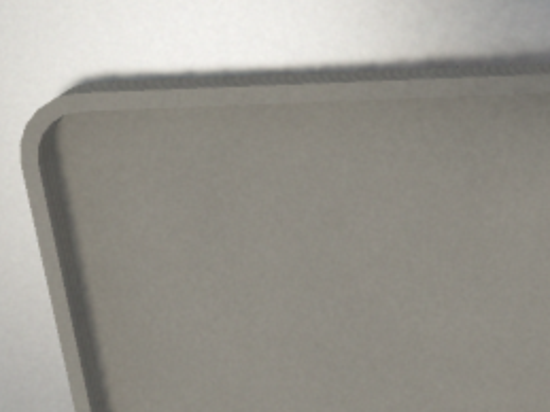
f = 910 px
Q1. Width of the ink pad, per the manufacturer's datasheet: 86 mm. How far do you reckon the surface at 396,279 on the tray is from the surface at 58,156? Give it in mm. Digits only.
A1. 100

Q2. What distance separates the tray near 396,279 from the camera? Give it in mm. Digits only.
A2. 263

